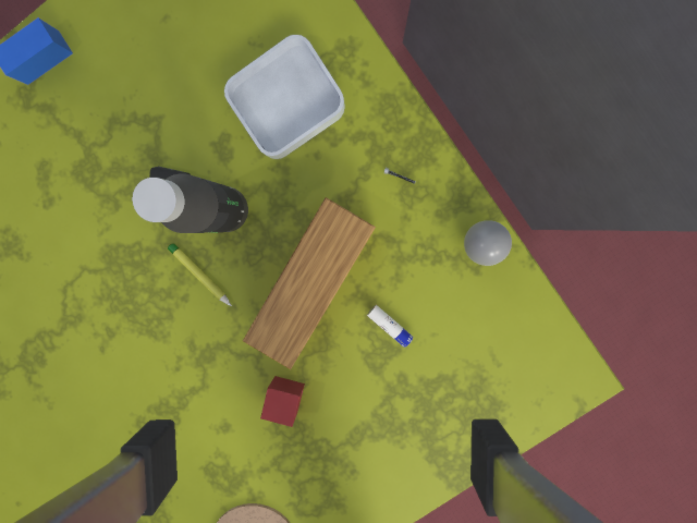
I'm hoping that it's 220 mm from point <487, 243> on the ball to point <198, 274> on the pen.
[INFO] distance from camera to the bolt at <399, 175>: 391 mm.
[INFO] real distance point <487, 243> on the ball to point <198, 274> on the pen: 283 mm.
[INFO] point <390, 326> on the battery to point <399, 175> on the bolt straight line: 149 mm.
